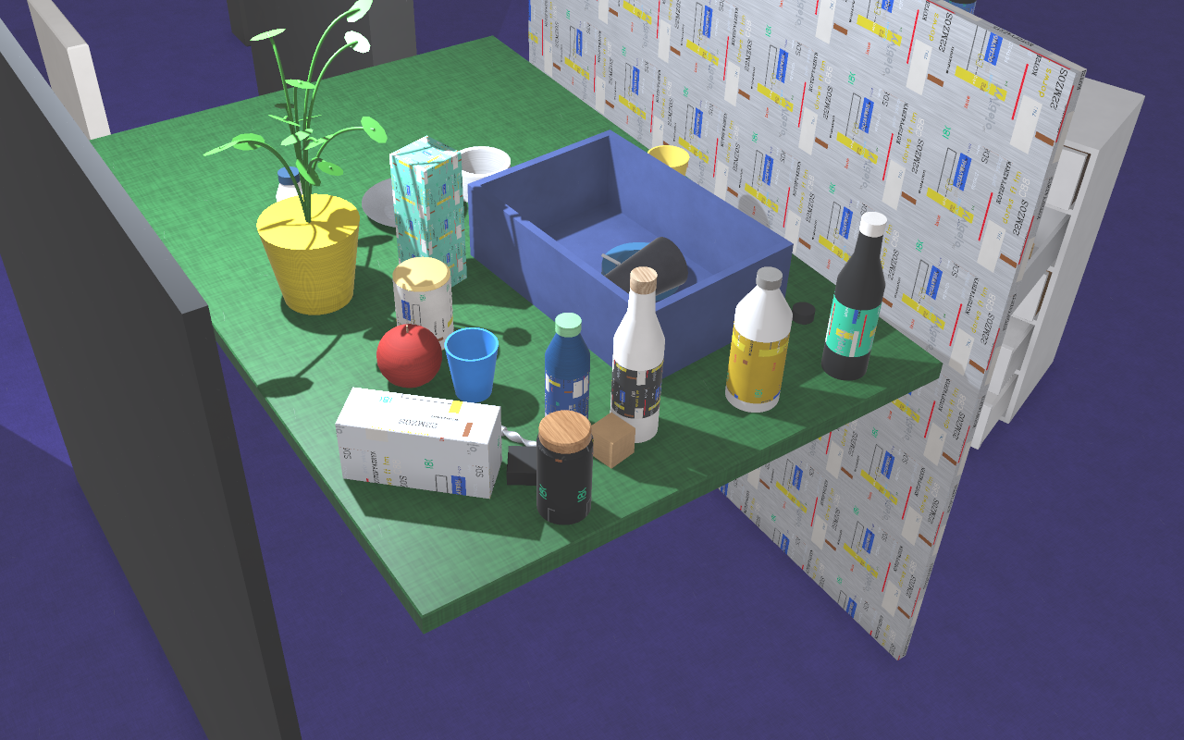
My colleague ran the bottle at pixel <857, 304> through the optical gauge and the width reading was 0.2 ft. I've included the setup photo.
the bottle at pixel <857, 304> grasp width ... 0.2 ft
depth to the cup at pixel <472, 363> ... 5.1 ft
